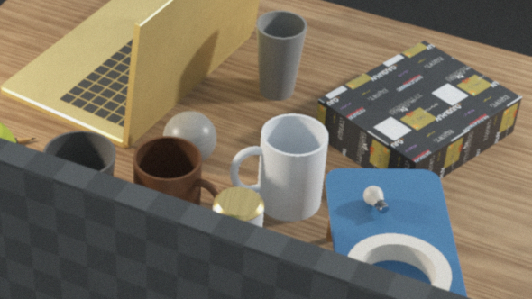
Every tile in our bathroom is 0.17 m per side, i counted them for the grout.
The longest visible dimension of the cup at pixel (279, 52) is 0.12 m.
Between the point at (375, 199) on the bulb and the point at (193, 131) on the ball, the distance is 0.27 m.
